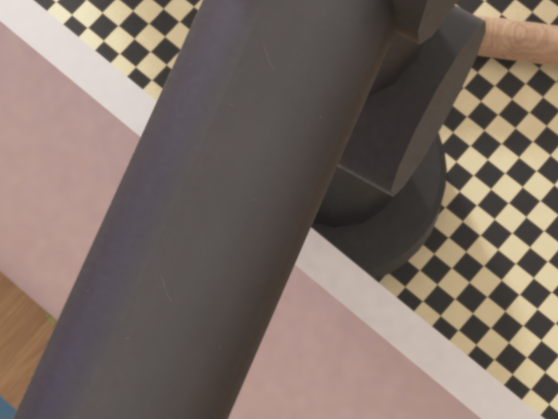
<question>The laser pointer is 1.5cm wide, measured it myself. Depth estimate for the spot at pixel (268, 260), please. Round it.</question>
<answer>68cm</answer>
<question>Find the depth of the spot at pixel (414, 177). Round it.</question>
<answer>107cm</answer>
